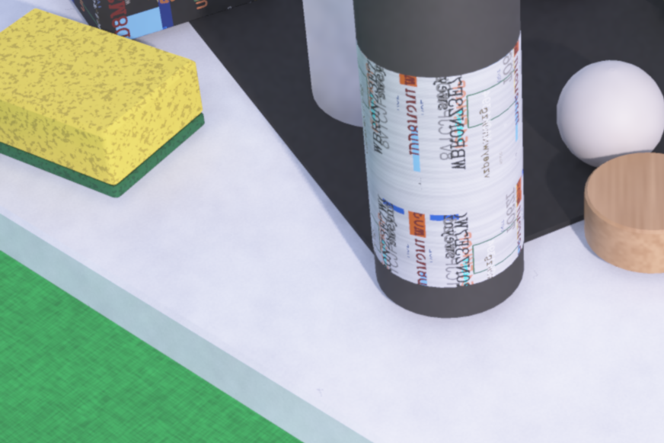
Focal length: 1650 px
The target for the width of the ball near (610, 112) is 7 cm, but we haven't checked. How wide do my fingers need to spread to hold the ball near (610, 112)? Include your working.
Depth ~ 64.5 cm
Edge pixels: (558, 125), (662, 96)
Size in pixels = sqrt((662 - 558)**2 + (125 - 96)**2) = 108 px
Actual size = depth * size in pixels / focal length = 64.5 * 108 / 1650 = 4.2 cm
